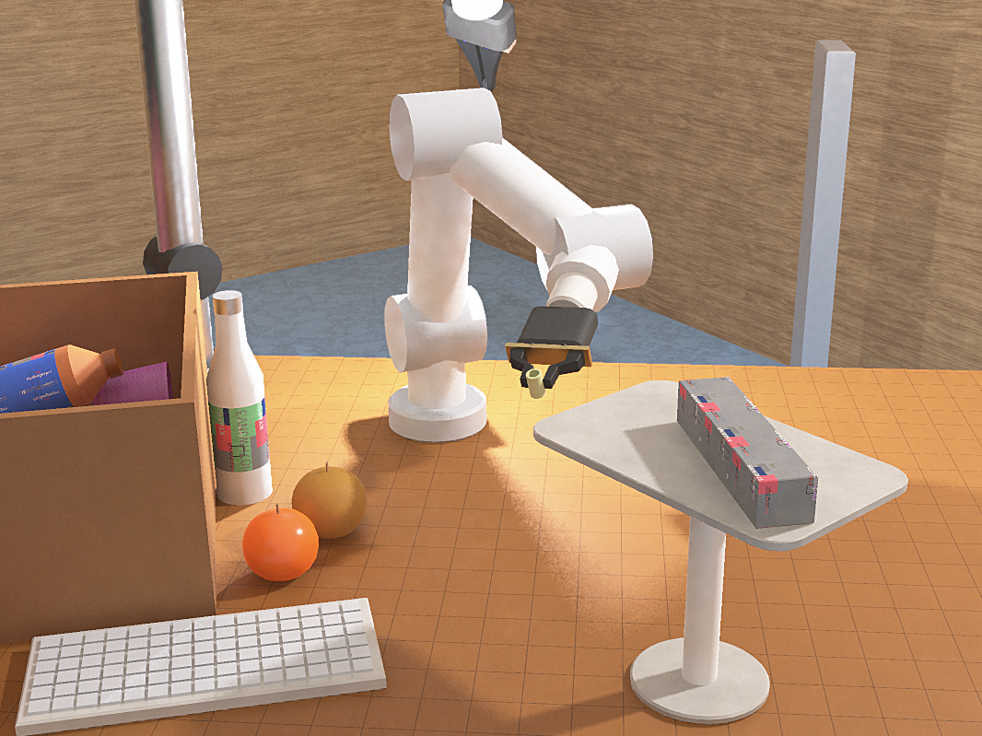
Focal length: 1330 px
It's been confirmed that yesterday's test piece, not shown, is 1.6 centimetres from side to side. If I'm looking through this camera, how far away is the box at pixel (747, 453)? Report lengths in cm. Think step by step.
Real span ≈ 5.5 cm
Endpoints: (716, 474), (775, 430)
Span in the image = √((775 − 716)² + (474 − 430)²) = 74 px
Distance = focal length × real span ÷ span in the image = 1330 × 5.5 ÷ 74 = 98.9 cm
